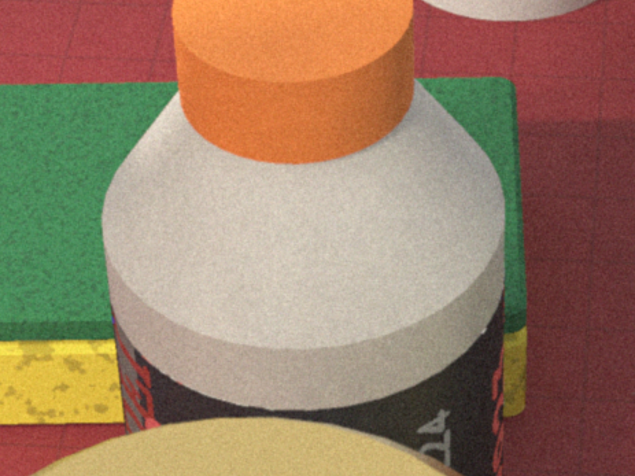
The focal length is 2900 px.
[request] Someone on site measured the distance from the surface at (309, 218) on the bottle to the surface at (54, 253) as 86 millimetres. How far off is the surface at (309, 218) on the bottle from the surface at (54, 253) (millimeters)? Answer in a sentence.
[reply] Measured in 3D, the distance from the surface at (309, 218) on the bottle to the surface at (54, 253) is 86 millimetres.
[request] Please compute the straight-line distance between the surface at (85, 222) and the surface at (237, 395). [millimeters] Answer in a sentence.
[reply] The surface at (85, 222) and the surface at (237, 395) are 80 millimetres apart.
